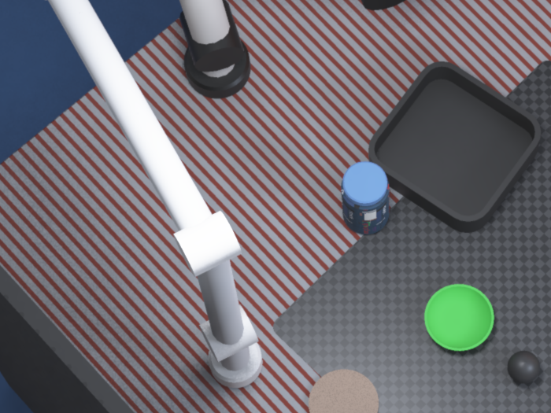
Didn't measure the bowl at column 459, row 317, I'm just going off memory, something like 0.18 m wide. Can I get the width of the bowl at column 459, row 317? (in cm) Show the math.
Depth ≈ 289.0 cm
Edges: (424, 317), (493, 317)
Apparent size = 493 − 424 = 69 px
Focal length ≈ 2200 px
Real size = depth × apparent size ÷ focal length = 289.0 × 69 ÷ 2200 = 9.1 cm
